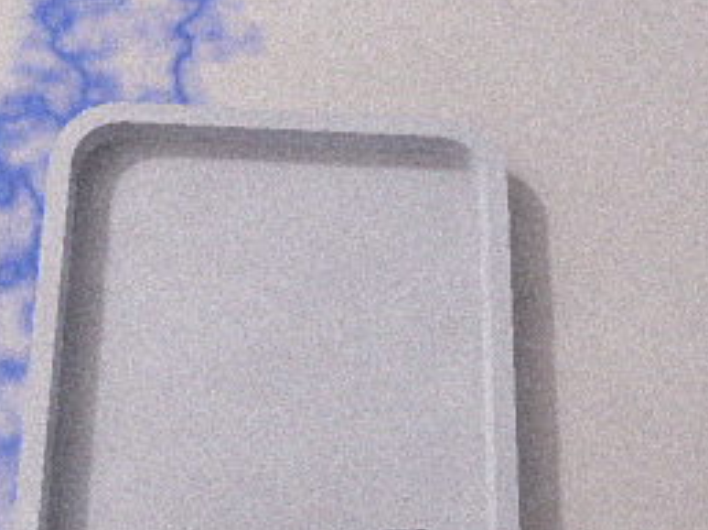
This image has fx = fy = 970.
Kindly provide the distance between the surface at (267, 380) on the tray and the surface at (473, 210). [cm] 6.6 cm.
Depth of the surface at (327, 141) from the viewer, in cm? 24.1 cm.
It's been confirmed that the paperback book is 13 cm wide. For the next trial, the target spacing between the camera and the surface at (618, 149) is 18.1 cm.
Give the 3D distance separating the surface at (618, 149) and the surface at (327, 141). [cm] 7.6 cm.
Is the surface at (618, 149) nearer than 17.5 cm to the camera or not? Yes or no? No.
